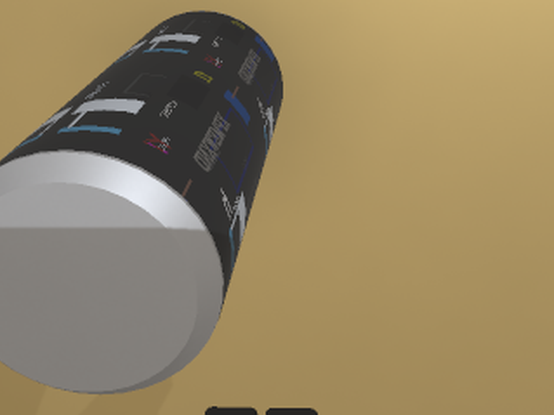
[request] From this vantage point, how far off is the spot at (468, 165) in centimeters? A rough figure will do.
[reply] 27 cm
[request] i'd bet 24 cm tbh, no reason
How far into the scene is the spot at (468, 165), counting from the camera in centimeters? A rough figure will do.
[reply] 27 cm
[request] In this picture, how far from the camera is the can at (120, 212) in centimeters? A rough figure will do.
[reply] 13 cm
